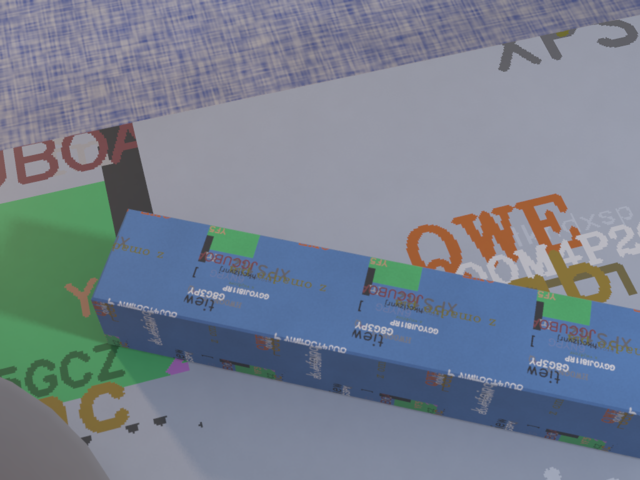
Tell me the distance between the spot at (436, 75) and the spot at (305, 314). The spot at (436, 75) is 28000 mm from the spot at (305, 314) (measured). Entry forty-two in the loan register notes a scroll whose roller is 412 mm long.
It looks closer to 161 mm, so I'd double-check that 28000 mm.
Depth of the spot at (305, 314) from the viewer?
Around 346 mm
